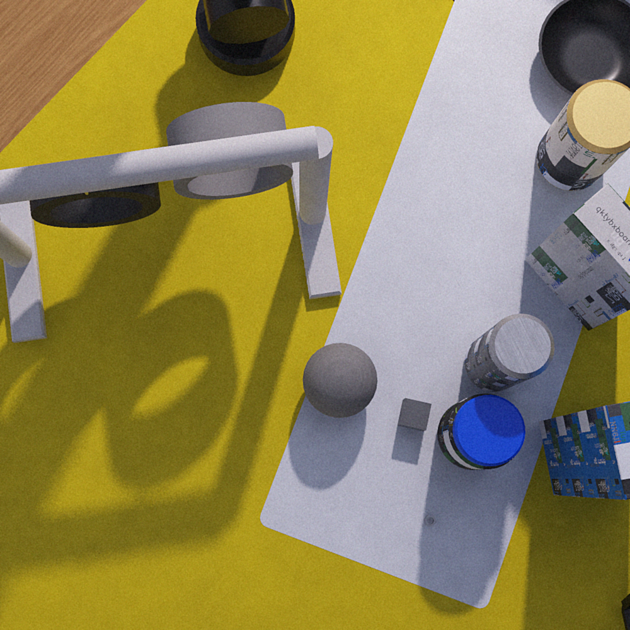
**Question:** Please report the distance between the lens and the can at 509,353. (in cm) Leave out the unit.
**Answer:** 82.8

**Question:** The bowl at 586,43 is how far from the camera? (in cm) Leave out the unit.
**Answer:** 100.8

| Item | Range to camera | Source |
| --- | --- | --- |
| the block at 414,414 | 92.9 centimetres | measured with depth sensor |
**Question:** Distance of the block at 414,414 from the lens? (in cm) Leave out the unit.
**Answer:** 92.9

